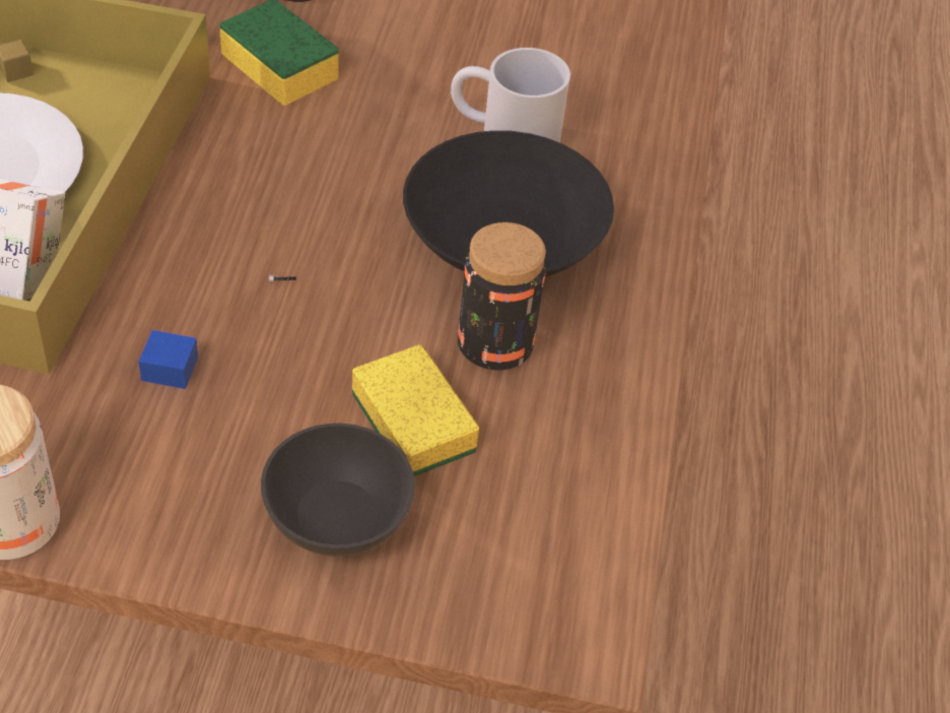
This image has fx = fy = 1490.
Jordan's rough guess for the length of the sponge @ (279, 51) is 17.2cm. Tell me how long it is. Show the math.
Depth ≈ 145.4 cm
Edges: (237, 15), (322, 86)
Span in the image = sqrt((322 - 237)^2 + (86 - 15)^2) = 111 px
Real span = depth * span in the image / focal length = 145.4 * 111 / 1490 = 10.8 cm
